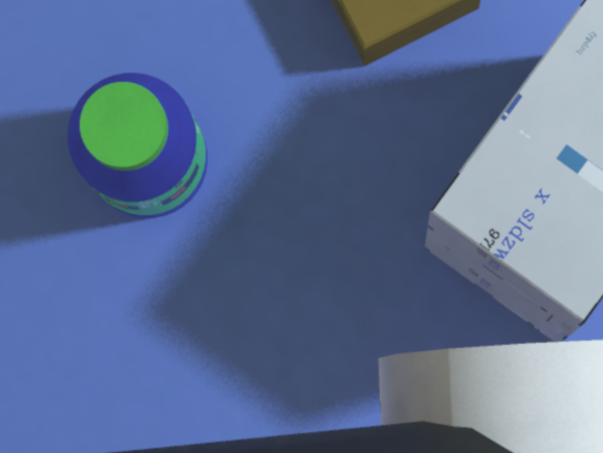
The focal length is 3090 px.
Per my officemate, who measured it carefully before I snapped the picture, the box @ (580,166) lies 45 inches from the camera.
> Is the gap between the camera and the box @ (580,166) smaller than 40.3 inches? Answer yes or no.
No
